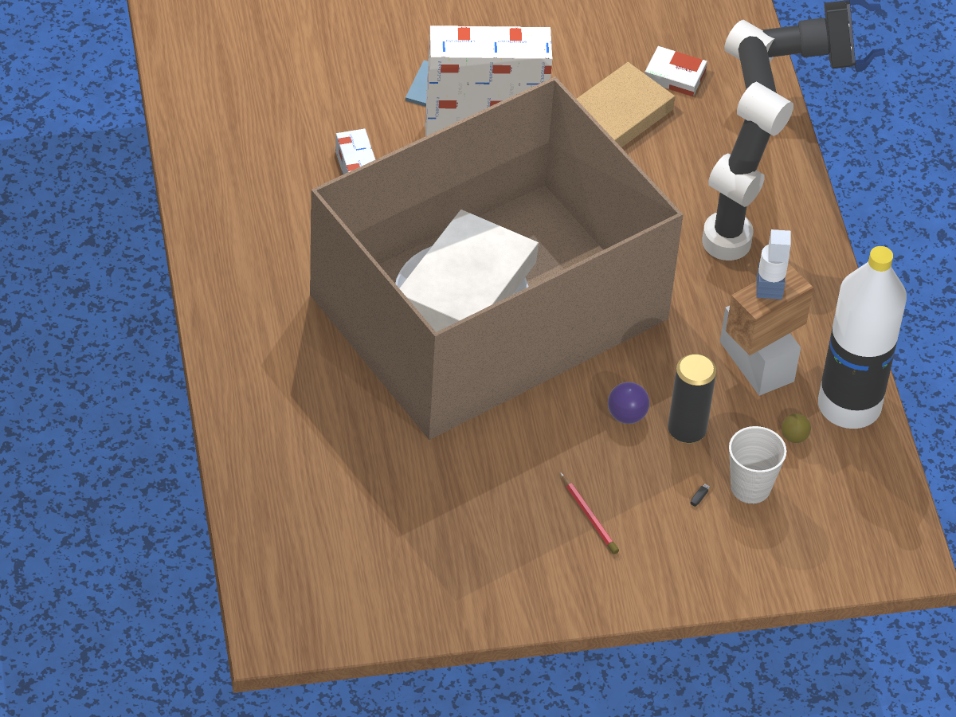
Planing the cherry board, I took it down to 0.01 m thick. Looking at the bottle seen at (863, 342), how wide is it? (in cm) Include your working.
Distance from the camera ≈ 443.4 cm
Edge pixels: (832, 330), (895, 343)
Size in pixels = √((895 - 832)² + (343 - 330)²) = 64 px
Focal length ≈ 3350 px
Real size = distance from the camera · size in pixels / focal length = 443.4 · 64 / 3350 = 8.5 cm
